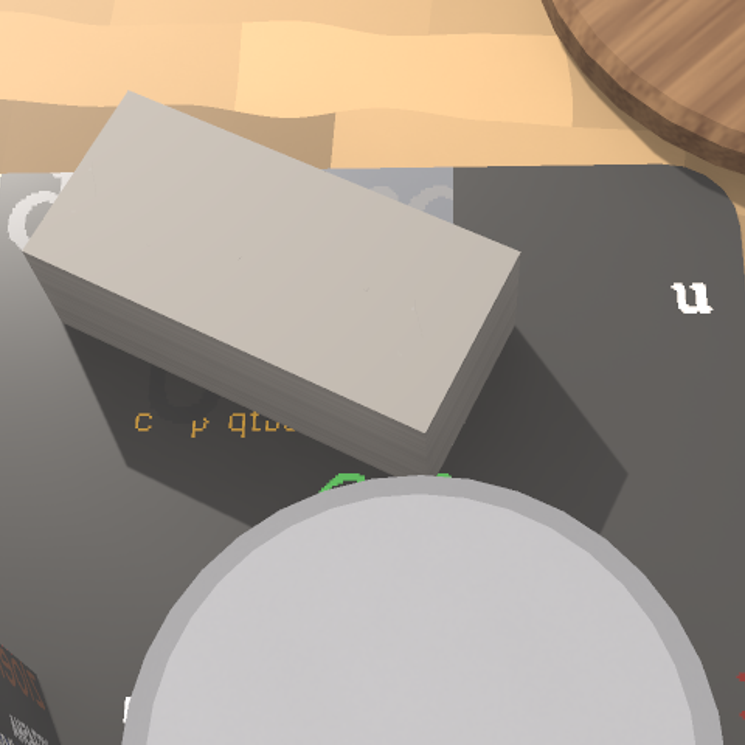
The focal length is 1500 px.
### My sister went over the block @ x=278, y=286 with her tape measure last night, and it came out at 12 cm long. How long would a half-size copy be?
6 cm

